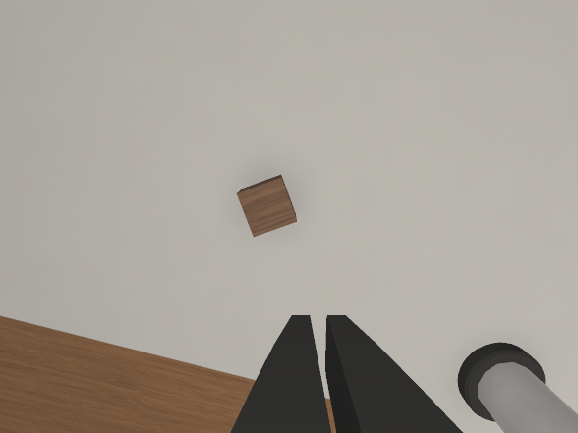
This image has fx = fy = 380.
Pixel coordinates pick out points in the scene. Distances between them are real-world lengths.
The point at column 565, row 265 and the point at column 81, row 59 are 55.1cm apart.
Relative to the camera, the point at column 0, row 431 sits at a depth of 142.3cm.
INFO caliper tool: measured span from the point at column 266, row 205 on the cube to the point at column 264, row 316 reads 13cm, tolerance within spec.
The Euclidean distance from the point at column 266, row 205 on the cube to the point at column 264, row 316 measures 13cm.
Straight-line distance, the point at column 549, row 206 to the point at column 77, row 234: 46.8cm.
